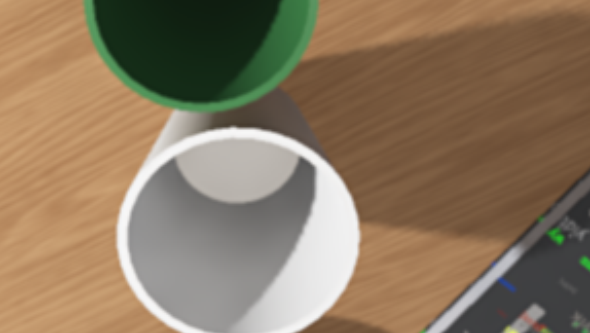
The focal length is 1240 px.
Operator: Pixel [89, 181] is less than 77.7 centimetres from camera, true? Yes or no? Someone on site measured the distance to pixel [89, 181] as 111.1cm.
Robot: no
